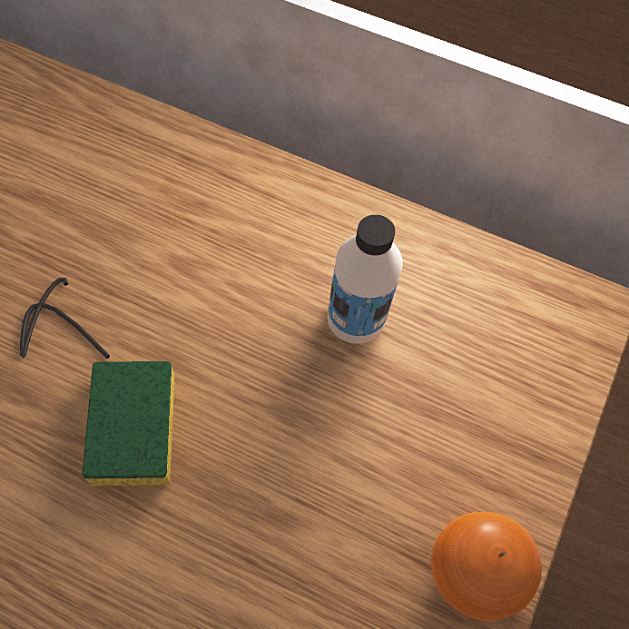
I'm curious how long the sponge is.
The span of the sponge along its longest direction is 11.1 centimeters.

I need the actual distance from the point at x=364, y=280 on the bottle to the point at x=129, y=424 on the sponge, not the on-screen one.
The Euclidean distance from the point at x=364, y=280 on the bottle to the point at x=129, y=424 on the sponge measures 23.3 centimeters.

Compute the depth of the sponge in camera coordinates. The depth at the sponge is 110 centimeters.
The sponge is at a depth of 110 centimeters.

